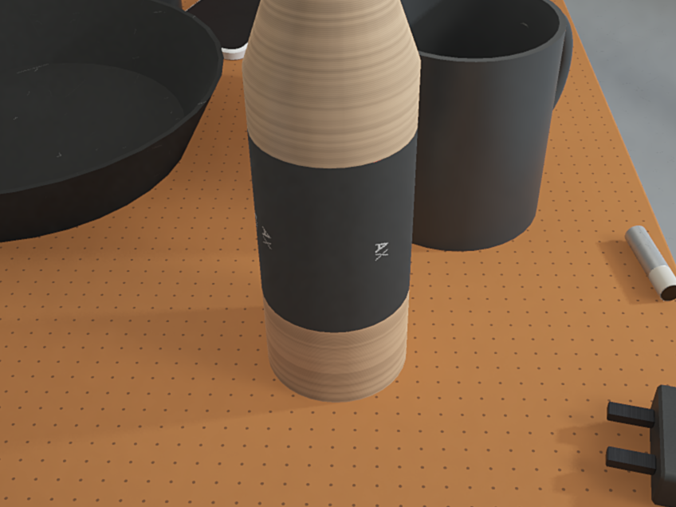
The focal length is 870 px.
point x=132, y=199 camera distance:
46.1 cm
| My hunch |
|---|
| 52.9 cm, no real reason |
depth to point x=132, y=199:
46.1 cm
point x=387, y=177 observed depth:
29.1 cm
